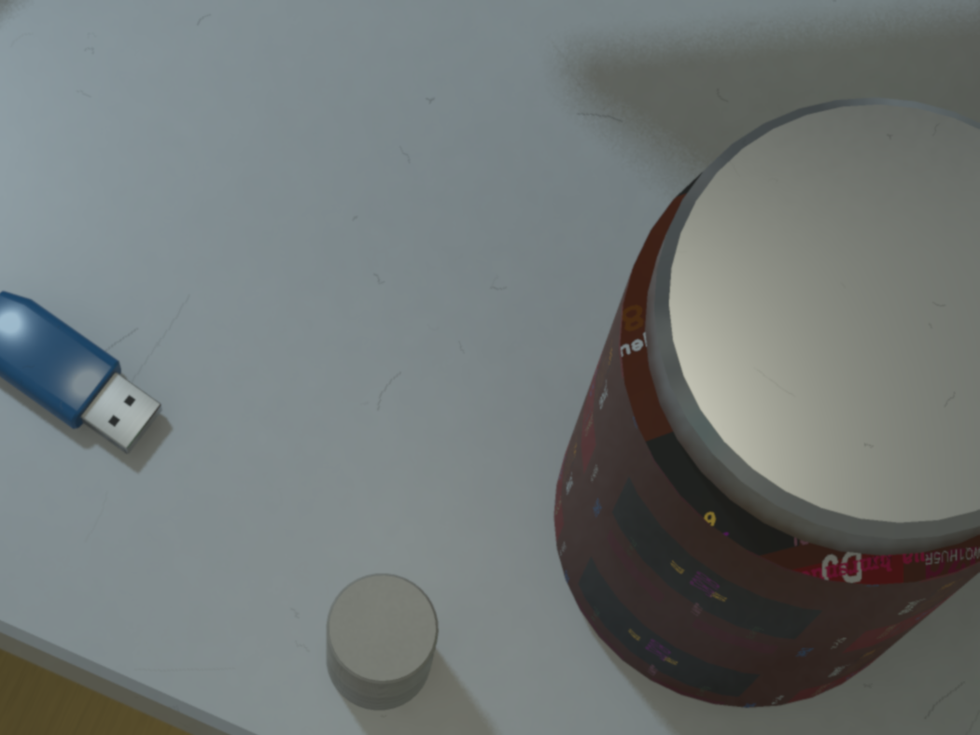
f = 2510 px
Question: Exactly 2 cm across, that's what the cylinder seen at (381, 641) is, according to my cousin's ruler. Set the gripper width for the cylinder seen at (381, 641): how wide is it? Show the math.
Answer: Actual size = 2.0 cm (as stated)
Answer: 2.0 cm
